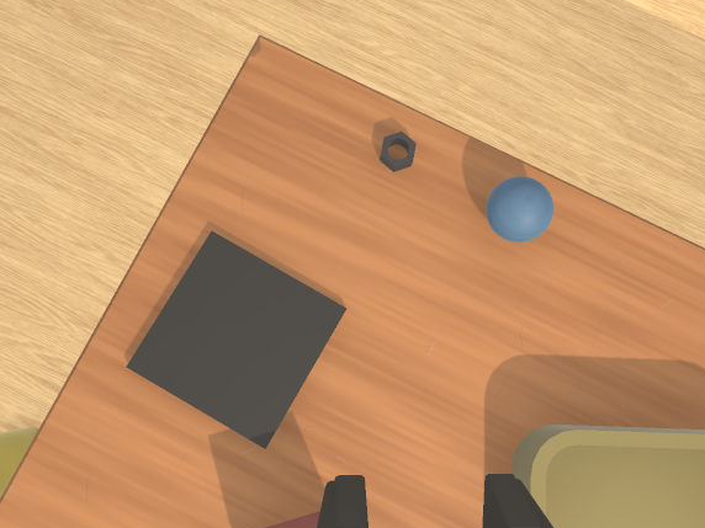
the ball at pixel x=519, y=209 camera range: 0.286 m
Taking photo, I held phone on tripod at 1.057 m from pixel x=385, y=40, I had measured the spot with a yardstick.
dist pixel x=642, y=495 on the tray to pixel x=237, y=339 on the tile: 0.202 m
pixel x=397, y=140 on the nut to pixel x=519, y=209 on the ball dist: 0.07 m
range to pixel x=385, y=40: 1.057 m
